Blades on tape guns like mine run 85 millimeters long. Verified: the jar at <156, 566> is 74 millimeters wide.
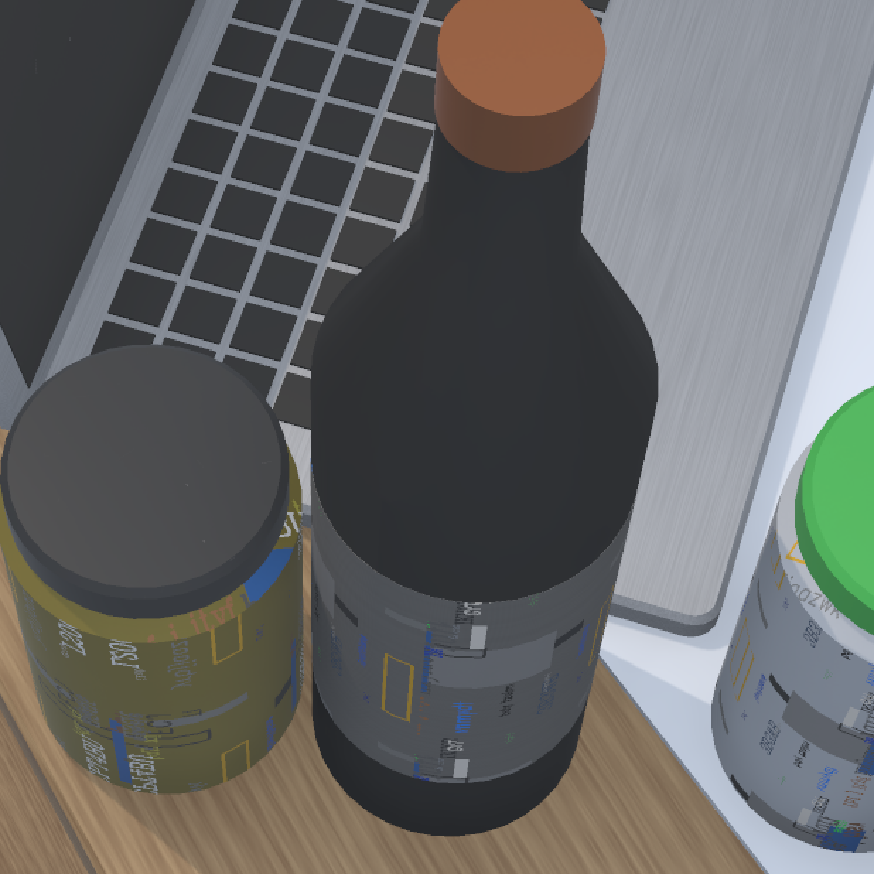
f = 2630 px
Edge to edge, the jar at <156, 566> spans 74 millimeters.
